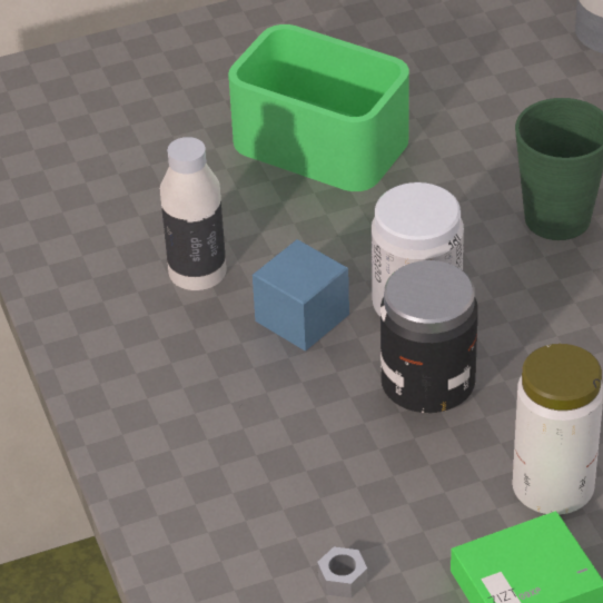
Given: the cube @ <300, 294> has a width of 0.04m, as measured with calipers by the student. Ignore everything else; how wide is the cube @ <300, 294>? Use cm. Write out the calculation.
Actual span = 4.0 cm (as stated)
Answer: 4.0 cm
